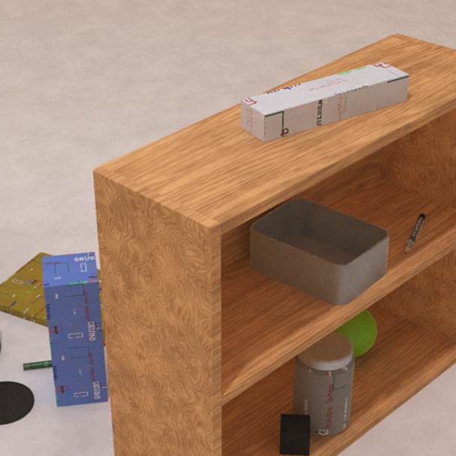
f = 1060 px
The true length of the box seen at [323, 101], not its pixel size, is 20.4 cm.
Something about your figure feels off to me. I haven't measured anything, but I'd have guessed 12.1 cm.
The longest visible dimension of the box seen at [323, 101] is 20.4 cm.
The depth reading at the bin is 135.9 cm.
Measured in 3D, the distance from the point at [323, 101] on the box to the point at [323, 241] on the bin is 25.6 cm.
